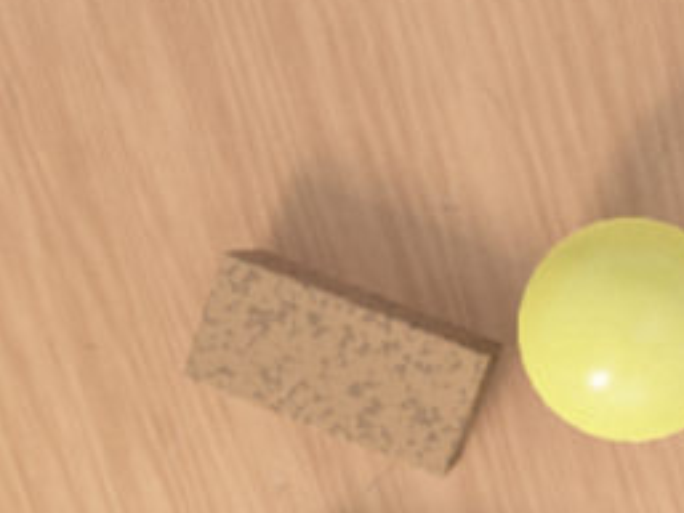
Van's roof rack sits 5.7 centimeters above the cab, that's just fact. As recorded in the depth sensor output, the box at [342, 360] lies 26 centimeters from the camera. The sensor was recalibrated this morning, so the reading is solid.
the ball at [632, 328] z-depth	20.4 centimeters
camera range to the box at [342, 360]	26 centimeters
